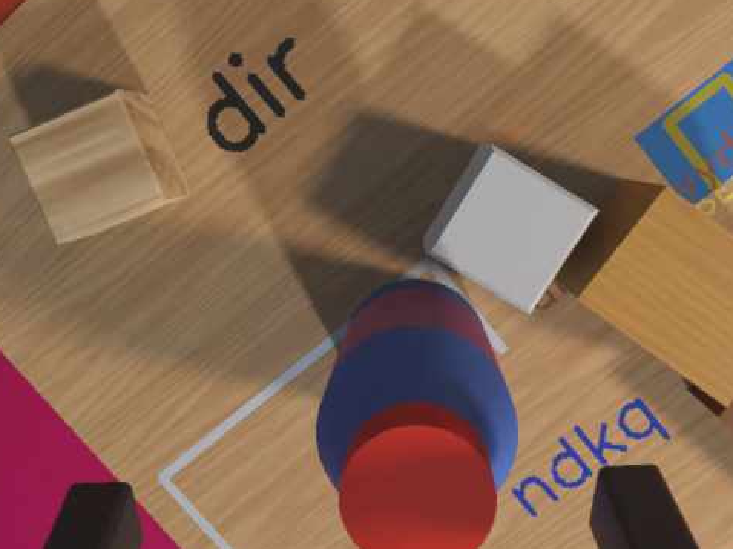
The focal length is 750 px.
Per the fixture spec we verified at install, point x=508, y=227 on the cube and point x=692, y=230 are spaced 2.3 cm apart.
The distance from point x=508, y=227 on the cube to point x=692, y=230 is 2.3 cm.
